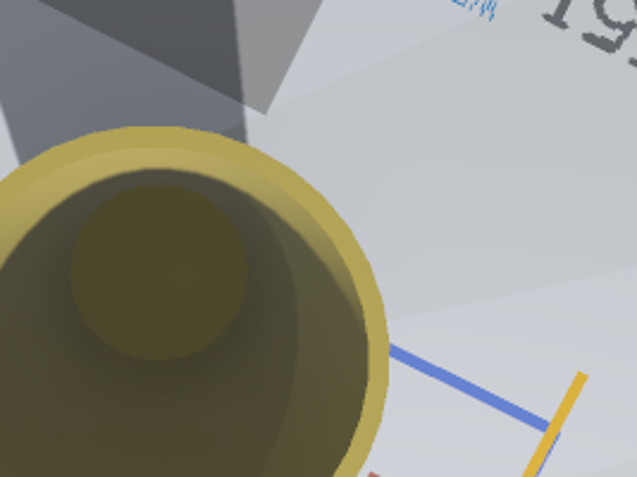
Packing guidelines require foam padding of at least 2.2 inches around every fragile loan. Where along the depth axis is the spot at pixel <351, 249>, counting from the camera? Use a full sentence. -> Relative to the camera, the spot at pixel <351, 249> sits at a depth of 6.5 inches.
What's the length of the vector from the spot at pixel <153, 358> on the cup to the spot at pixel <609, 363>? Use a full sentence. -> Between the spot at pixel <153, 358> on the cup and the spot at pixel <609, 363>, the distance is 4.3 inches.
